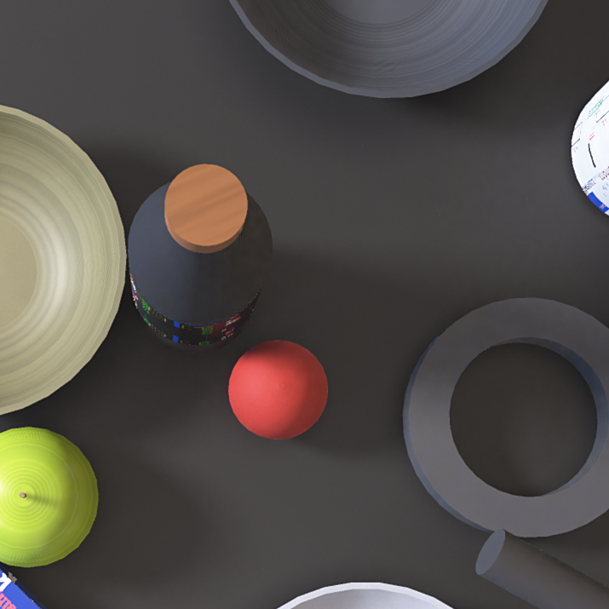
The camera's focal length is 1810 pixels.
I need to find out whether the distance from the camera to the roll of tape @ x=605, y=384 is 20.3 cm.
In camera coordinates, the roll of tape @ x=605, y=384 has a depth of 85.6 cm.
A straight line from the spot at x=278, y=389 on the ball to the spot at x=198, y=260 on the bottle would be 16 cm long.
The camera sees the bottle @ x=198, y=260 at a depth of 68.7 cm.
